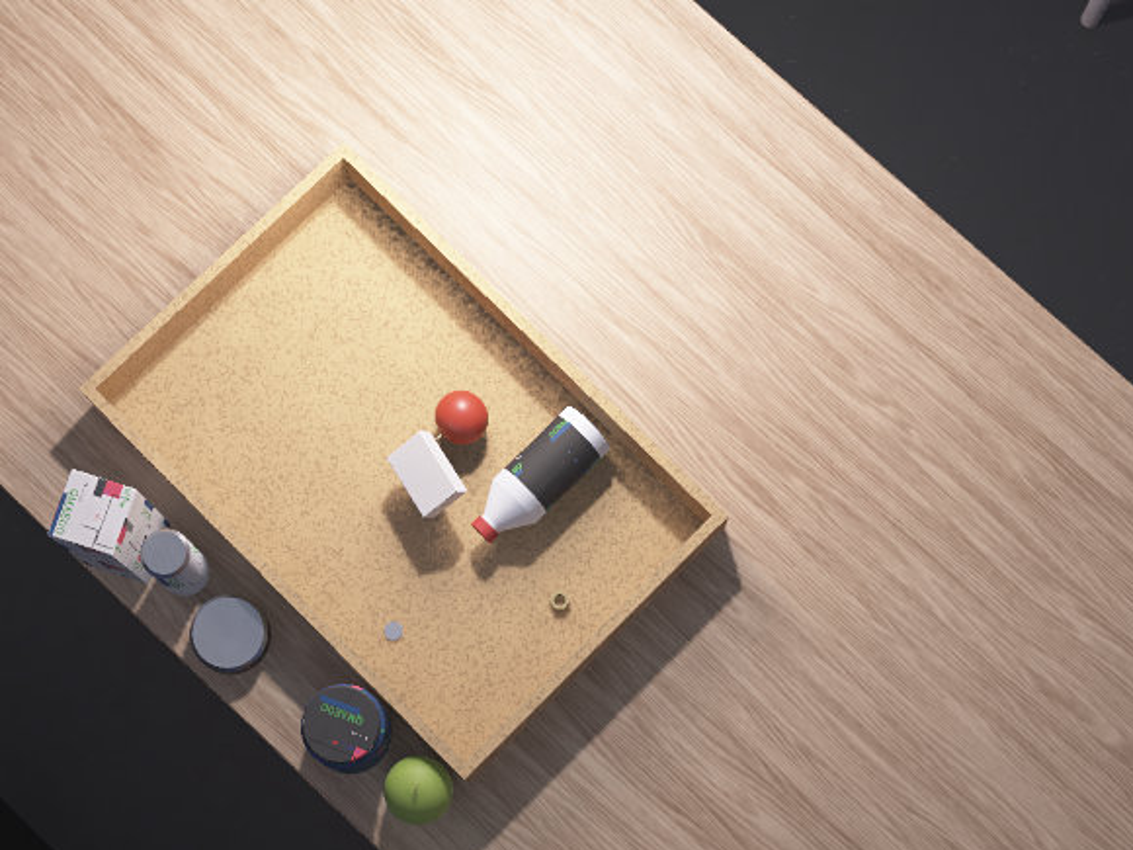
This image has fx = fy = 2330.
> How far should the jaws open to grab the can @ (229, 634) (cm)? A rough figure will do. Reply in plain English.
Approximately 9 centimetres.
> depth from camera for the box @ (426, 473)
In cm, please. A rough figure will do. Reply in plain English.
252 centimetres from the camera.
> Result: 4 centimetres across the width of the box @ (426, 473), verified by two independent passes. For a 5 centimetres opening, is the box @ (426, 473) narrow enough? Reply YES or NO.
YES.
